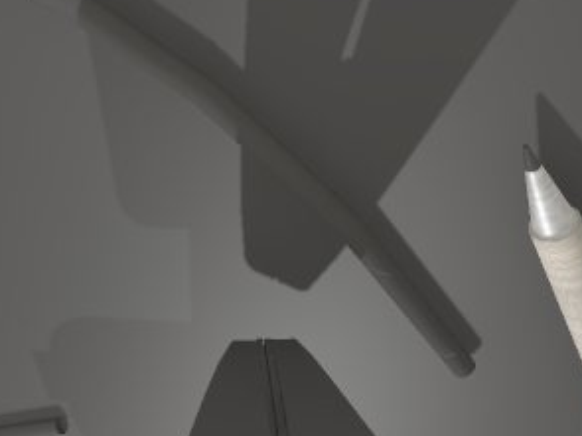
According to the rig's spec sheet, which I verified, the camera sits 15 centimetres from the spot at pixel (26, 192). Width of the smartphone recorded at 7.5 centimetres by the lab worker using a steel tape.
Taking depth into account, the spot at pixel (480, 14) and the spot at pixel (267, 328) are 8.5 centimetres apart.
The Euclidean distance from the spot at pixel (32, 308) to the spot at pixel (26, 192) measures 4.1 centimetres.
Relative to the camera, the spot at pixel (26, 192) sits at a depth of 15 centimetres.
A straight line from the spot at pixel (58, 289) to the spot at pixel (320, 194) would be 7.4 centimetres long.
